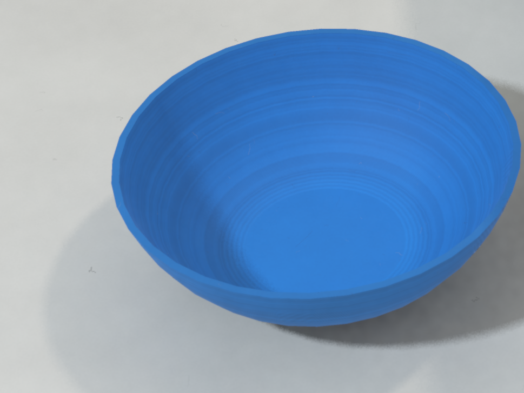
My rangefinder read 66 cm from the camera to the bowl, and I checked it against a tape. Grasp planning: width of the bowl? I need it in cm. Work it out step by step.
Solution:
Depth = 66.0 cm, as given
Edges: (111, 177), (516, 177)
Size in pixels = 516 - 111 = 405 px
Focal length ~ 1740 px
True size = depth * size in pixels / focal length = 66.0 * 405 / 1740 = 15.4 cm
